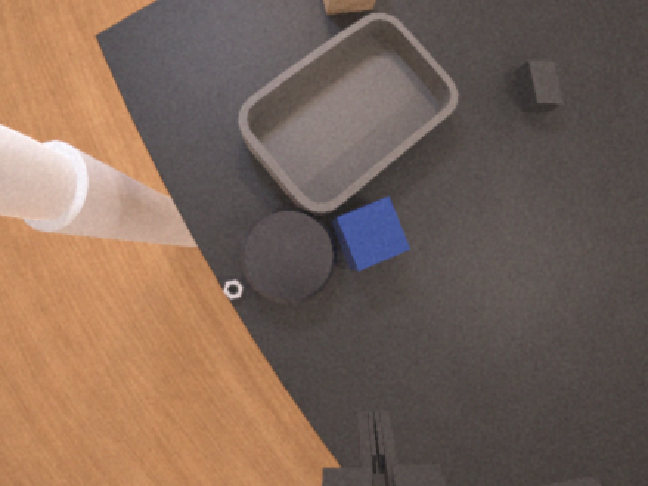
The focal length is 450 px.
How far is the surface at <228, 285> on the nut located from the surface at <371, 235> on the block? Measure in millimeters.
140
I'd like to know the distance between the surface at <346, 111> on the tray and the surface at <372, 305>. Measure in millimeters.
191
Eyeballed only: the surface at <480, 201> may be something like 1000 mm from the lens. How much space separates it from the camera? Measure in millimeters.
444
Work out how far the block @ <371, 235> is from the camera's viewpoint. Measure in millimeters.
383
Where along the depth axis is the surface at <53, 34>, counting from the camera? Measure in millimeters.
1114
